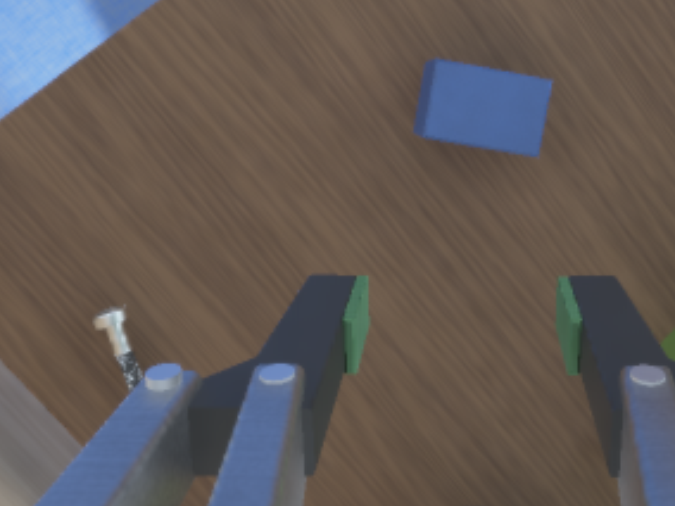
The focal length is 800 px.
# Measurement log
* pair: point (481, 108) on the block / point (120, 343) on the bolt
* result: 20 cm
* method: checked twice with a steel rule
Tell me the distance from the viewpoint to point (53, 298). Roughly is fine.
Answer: 40 cm
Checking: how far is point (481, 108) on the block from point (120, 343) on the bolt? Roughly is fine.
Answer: 20 cm
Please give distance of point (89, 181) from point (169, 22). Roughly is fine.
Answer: 8 cm
